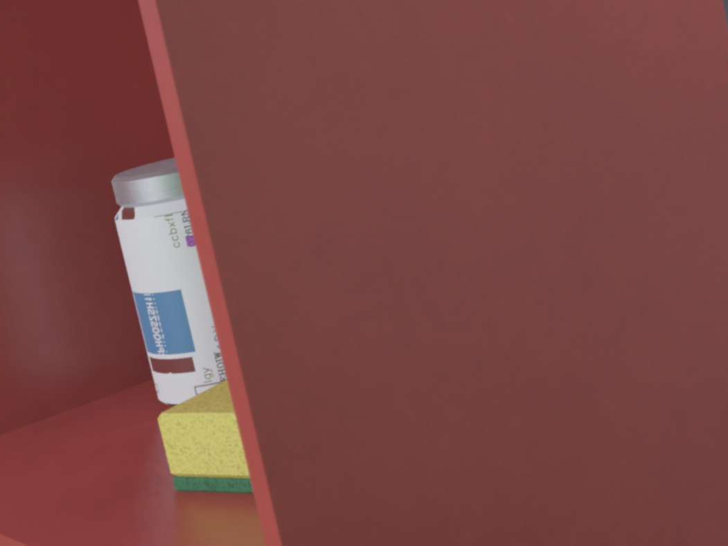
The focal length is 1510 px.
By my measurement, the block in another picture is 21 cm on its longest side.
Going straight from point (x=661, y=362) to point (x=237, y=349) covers 17 cm.
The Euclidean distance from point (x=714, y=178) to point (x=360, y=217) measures 15 cm.
